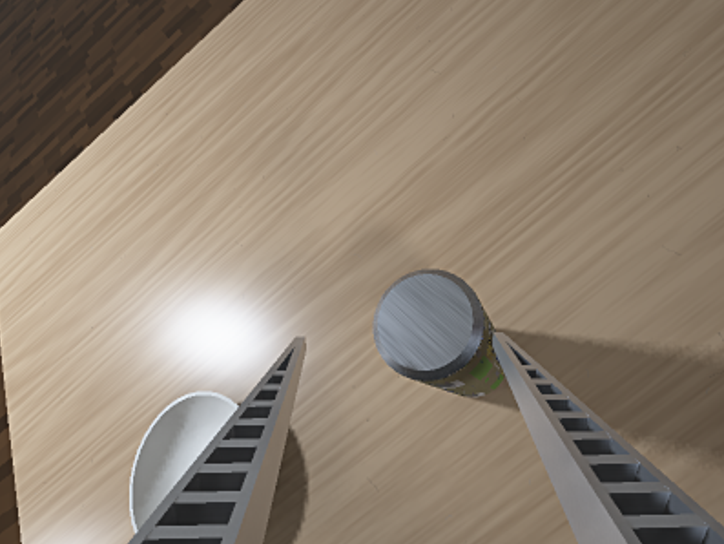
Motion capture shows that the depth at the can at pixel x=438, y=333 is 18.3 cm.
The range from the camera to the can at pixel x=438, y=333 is 18.3 cm.
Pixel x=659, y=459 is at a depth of 24.1 cm.
